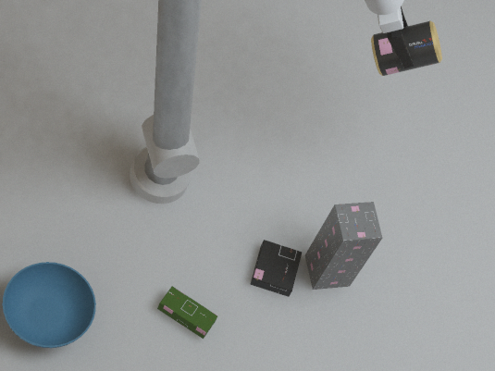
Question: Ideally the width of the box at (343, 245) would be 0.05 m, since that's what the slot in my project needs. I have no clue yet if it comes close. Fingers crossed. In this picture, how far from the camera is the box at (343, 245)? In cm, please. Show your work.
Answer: True size ≈ 10.0 cm
Edges: (319, 231), (367, 260)
Apparent size = sqrt((367 - 319)^2 + (260 - 231)^2) = 56 px
Focal length ≈ 1410 px
Distance = focal length * true size / apparent size = 1410 * 10.0 / 56 = 251.8 cm
